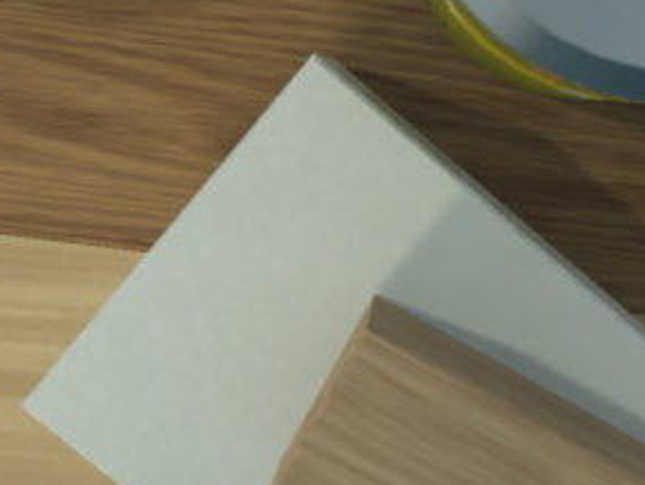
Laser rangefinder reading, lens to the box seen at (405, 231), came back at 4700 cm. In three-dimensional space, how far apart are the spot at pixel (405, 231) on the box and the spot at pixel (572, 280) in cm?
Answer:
About 3 cm.
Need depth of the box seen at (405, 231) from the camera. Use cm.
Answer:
It looks closer to 21.5 cm, so I'd double-check that 4700 cm.
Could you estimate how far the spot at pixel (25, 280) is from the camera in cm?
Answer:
About 27.7 cm.
